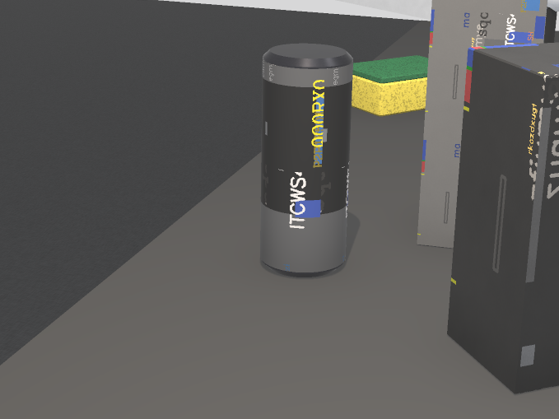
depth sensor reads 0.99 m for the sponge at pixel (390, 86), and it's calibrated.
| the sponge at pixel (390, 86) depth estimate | 0.99 m |
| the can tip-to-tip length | 0.14 m |
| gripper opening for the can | 0.05 m |
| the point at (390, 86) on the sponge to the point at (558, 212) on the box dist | 0.52 m |
